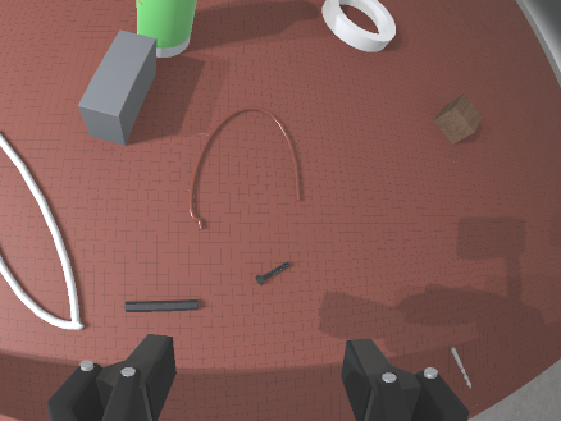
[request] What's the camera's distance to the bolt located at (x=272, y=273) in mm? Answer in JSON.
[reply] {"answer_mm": 274}
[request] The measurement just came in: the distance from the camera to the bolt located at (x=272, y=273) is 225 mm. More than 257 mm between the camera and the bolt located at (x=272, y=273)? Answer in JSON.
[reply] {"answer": false}
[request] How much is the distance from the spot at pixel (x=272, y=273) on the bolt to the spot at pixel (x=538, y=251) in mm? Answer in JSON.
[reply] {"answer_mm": 376}
